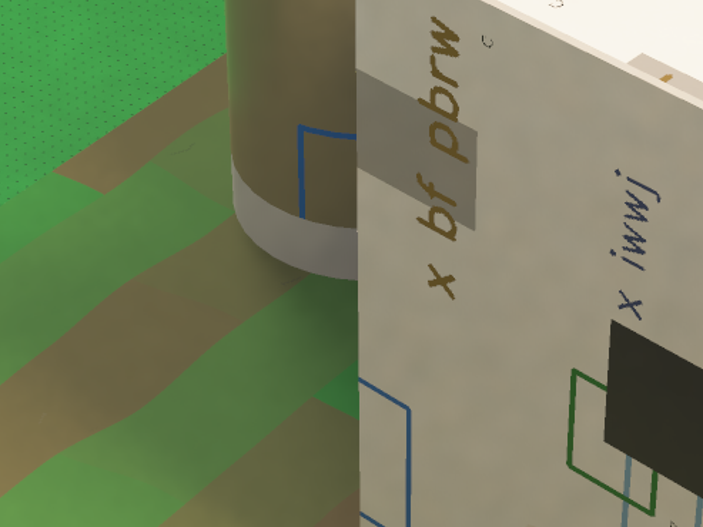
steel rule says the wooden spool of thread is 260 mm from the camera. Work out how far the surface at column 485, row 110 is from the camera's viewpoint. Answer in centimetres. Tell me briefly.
Maybe 47.5 centimeters.

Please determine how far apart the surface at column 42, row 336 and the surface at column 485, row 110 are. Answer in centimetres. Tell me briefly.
Somewhere around 19.7 centimeters.

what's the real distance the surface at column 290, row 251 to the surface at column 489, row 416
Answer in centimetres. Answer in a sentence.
My estimate is 15.6 centimeters.

